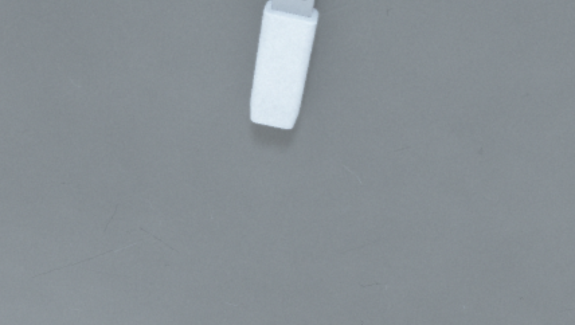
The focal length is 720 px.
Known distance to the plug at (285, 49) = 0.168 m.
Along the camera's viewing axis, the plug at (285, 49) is 0.168 m out.
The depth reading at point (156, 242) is 0.224 m.
